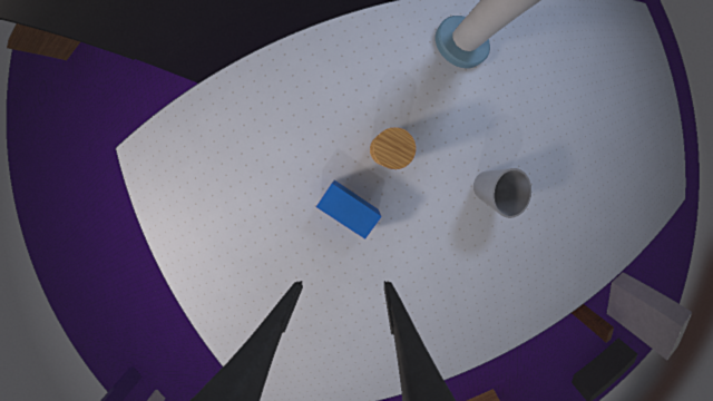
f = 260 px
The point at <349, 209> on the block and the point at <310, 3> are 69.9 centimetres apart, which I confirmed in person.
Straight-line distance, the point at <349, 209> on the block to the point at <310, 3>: 69.9 centimetres.
